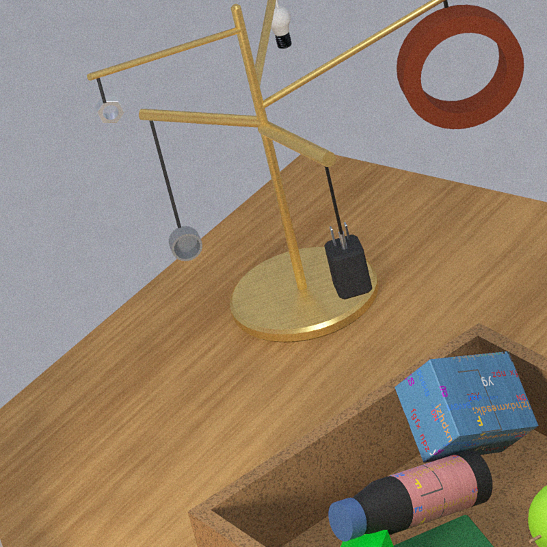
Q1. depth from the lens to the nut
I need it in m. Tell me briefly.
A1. 2.02 metres, roughly.

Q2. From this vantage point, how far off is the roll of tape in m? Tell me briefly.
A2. Maybe 2.18 metres.

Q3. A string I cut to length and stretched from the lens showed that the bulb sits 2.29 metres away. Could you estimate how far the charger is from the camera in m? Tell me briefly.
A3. 2.12 metres from the camera.

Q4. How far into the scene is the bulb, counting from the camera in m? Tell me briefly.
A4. It's 2.29 metres, as stated.

